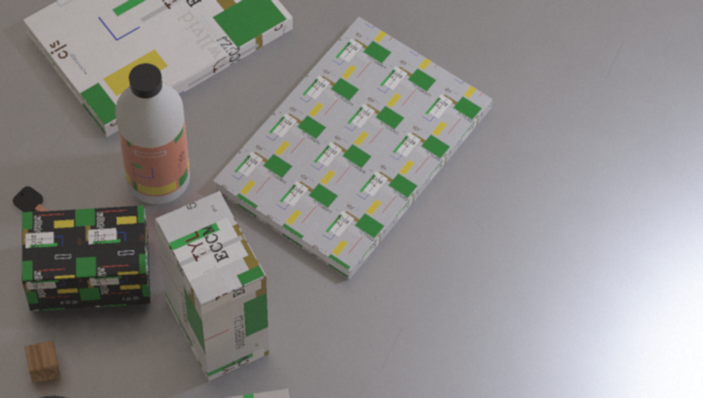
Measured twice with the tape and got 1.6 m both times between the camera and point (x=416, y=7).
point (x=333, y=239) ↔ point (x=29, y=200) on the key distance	0.2 m.
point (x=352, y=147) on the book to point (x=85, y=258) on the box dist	0.2 m.
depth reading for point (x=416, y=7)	1.6 m.
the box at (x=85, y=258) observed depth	1.4 m.
